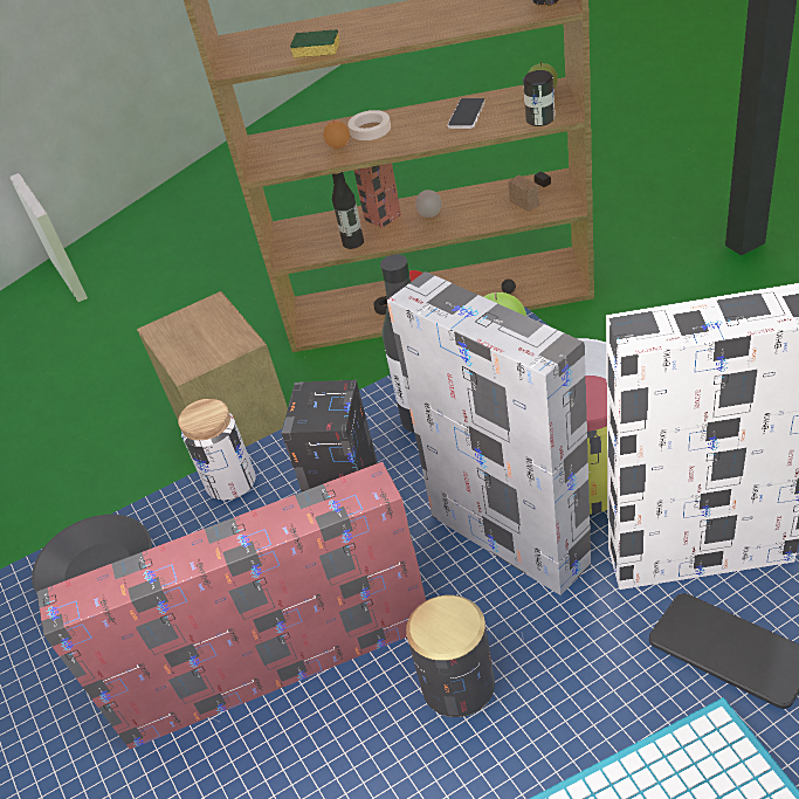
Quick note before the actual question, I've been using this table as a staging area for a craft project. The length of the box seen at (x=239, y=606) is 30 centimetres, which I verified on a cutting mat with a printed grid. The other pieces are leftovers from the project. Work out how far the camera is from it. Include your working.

Real span ≈ 30.0 cm (from the question)
Endpoints: (72, 674), (413, 546)
Span in the image = √((413 - 72)² + (674 - 546)²) = 364 px
Focal length ≈ 1010 px
Distance from the camera = focal length · real span / span in the image = 1010 · 30.0 / 364 = 83.2 cm
